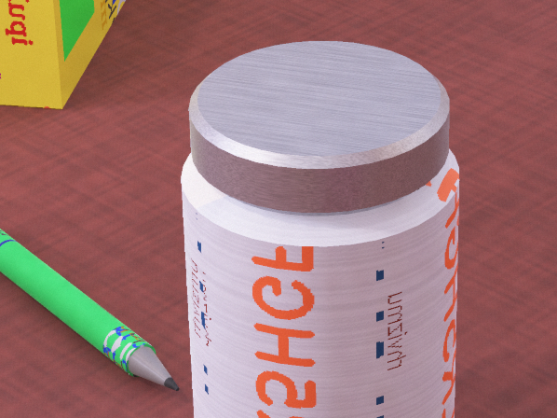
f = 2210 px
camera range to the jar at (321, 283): 48.5 cm
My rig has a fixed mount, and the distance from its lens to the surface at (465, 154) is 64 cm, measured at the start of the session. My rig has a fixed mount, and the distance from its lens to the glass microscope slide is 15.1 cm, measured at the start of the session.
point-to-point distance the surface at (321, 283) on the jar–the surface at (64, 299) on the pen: 12.7 cm
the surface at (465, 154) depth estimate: 64 cm
